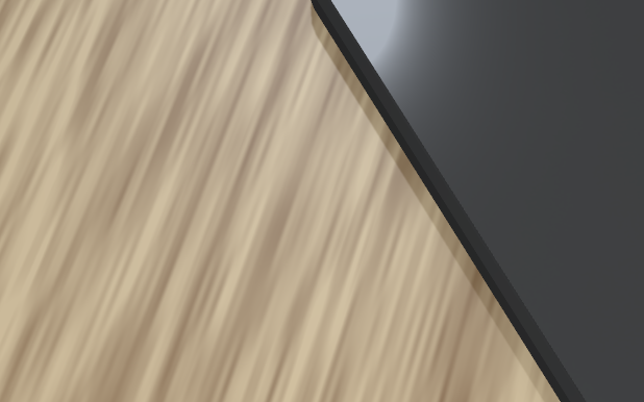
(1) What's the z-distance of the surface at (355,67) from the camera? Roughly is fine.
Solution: 0.4 metres
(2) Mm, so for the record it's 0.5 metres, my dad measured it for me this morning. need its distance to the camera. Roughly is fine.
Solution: 0.5 metres
